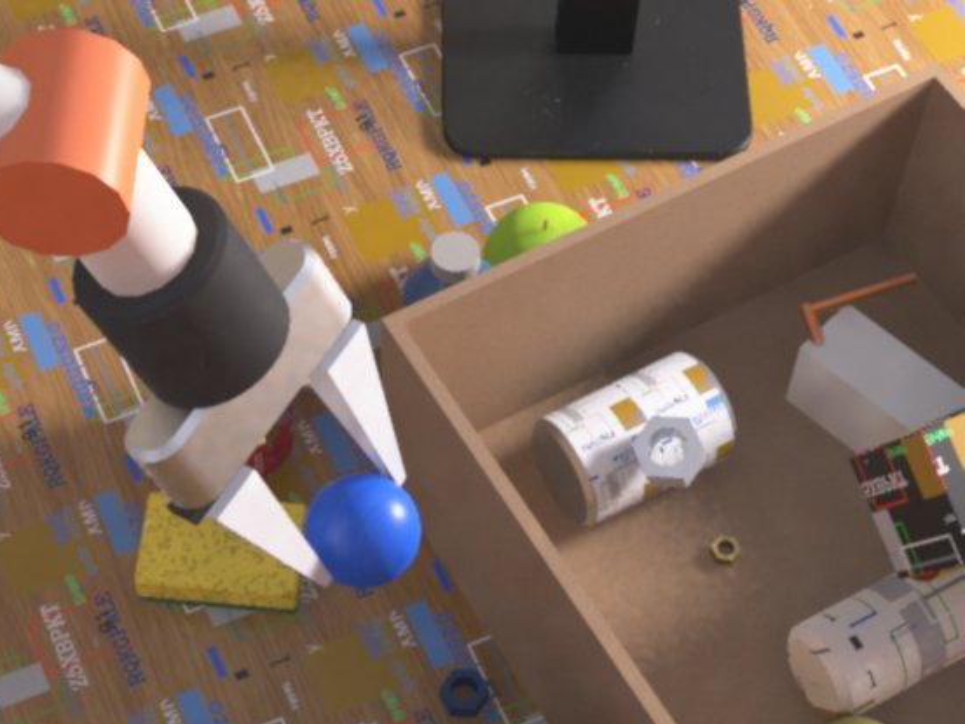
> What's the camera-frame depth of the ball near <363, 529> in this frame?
106 centimeters.
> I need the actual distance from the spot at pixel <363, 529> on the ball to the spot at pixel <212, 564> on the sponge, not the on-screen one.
32.2 centimeters.
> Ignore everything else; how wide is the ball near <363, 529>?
5.2 centimeters.
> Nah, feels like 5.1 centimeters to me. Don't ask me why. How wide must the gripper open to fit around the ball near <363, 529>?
5.2 centimeters.
